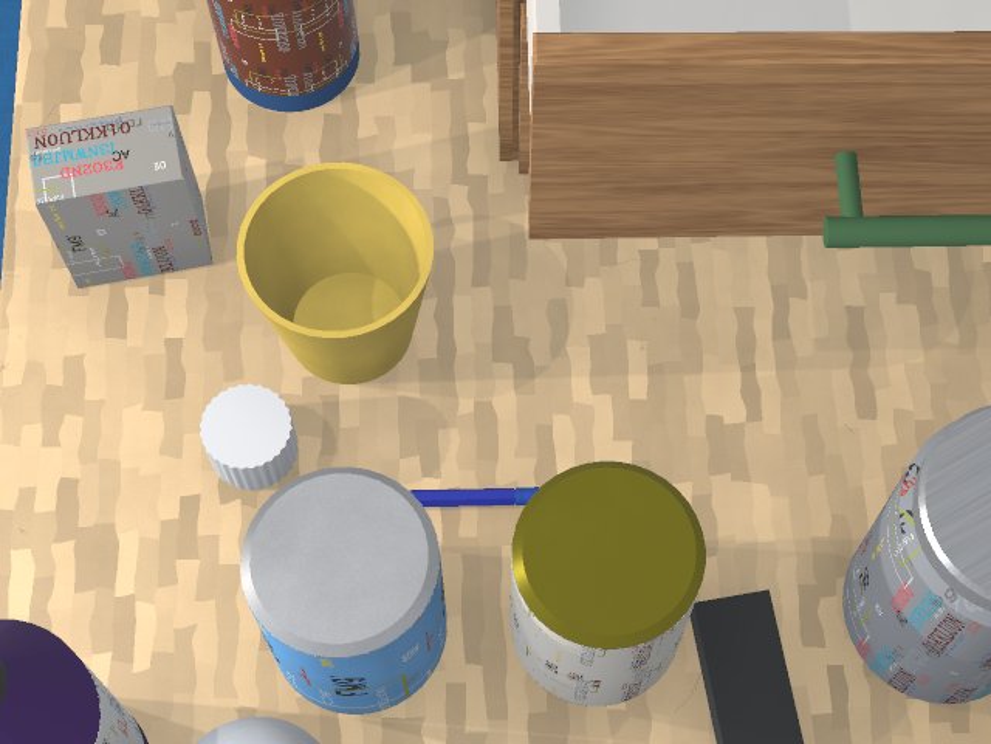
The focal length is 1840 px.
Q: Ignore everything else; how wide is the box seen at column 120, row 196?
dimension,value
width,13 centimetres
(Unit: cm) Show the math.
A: True size ≈ 13.0 cm (your figure)
No estimate is needed, so the answer is 13.0 cm.
